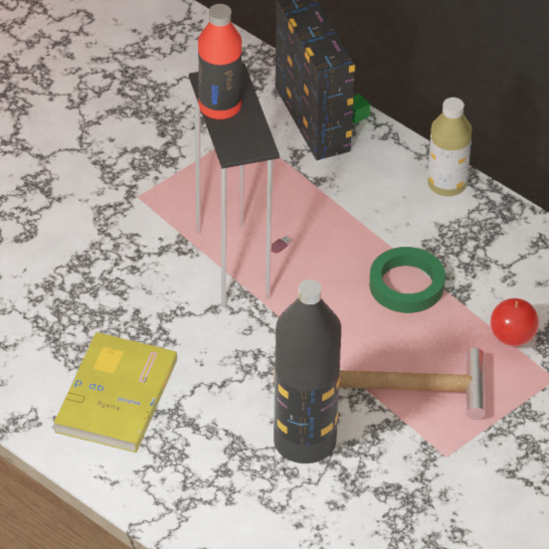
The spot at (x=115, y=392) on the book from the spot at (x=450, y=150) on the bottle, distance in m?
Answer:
0.63 m.
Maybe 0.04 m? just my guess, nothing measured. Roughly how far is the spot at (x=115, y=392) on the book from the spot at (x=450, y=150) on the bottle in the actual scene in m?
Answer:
0.63 m.
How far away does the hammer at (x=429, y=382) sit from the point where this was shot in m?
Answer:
4.26 m.
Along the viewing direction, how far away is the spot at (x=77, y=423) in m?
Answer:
4.21 m.
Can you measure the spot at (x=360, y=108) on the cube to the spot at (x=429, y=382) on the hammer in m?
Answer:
0.55 m.
